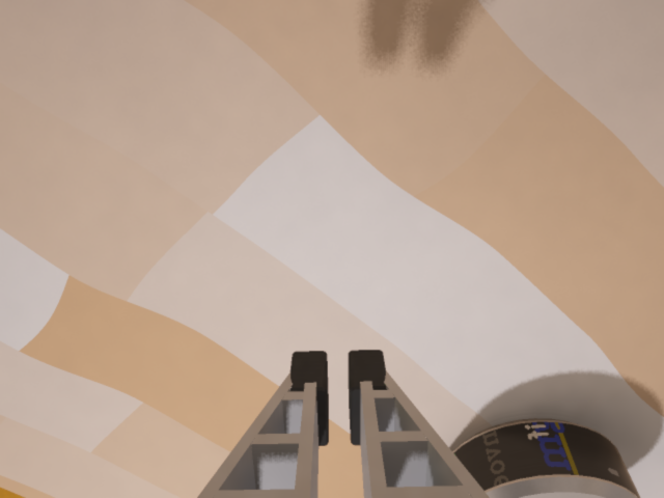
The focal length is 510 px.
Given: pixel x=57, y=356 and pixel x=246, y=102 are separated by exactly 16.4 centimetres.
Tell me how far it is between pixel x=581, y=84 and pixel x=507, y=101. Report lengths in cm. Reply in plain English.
Measured in 3D, the distance from pixel x=581, y=84 to pixel x=507, y=101 is 2.3 centimetres.
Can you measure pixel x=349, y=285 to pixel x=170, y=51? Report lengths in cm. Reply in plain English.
The vector from pixel x=349, y=285 to pixel x=170, y=51 has a length of 11.1 centimetres.
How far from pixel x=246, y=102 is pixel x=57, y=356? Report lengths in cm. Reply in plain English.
Straight-line distance, pixel x=57, y=356 to pixel x=246, y=102: 16.4 centimetres.
